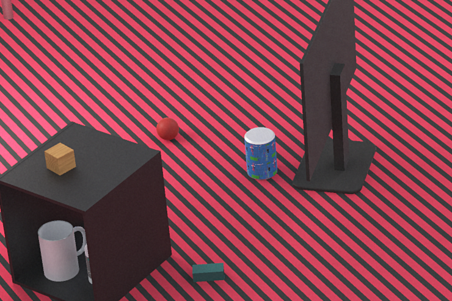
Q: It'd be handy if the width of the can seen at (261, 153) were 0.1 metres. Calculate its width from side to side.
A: 0.07 metres
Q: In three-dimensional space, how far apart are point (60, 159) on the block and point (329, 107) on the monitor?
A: 0.71 metres
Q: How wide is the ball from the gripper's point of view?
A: 0.05 metres
